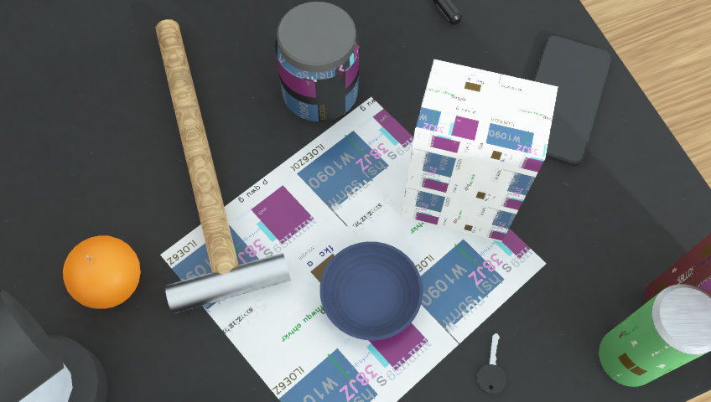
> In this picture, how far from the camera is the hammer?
684 millimetres.
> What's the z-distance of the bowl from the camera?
668 millimetres.
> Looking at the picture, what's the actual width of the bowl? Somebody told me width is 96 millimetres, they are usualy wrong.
93 millimetres.
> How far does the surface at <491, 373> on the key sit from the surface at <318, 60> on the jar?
322 millimetres.
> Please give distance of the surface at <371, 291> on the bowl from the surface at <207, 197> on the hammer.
178 millimetres.
